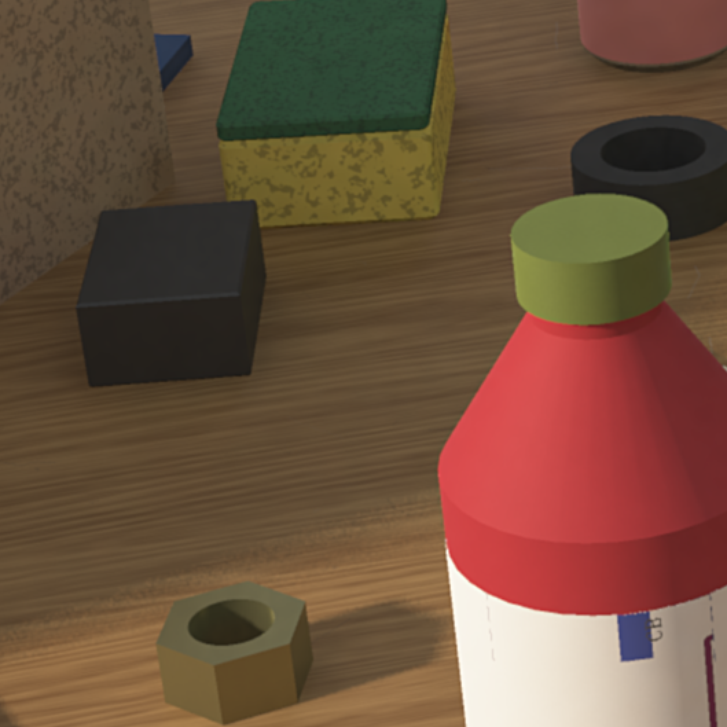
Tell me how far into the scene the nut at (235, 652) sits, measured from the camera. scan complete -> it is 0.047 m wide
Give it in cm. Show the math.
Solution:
Physical span ≈ 4.7 cm (from the question)
Edge pixels: (160, 665), (309, 641)
Span in pixels = √((309 - 160)² + (665 - 641)²) = 151 px
Focal length ≈ 3460 px
Distance = focal length × physical span / span in pixels = 3460 × 4.7 / 151 = 107.7 cm
